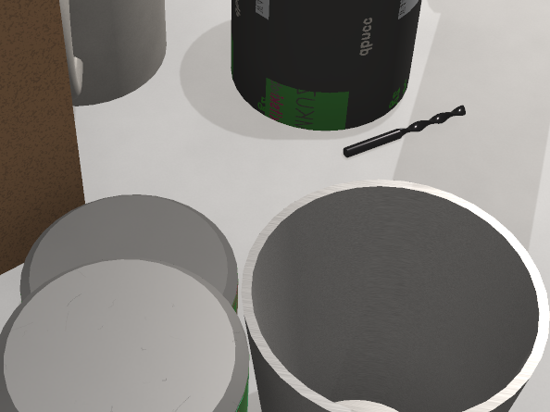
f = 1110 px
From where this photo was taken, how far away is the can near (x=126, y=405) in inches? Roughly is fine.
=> Approx. 12 inches
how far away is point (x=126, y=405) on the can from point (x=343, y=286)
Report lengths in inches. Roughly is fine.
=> Approx. 4 inches
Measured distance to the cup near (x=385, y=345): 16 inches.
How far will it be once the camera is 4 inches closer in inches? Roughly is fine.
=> 12 inches
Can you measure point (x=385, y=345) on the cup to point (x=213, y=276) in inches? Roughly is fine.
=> Approx. 3 inches
